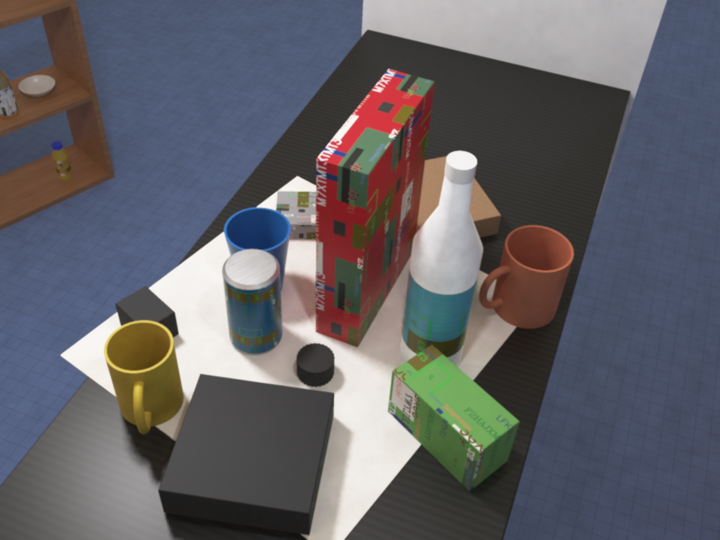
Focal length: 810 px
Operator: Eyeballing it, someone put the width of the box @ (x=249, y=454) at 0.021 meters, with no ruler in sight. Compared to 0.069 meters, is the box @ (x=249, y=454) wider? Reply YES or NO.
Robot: YES
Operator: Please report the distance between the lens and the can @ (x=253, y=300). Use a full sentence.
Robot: In camera coordinates, the can @ (x=253, y=300) has a depth of 0.916 meters.
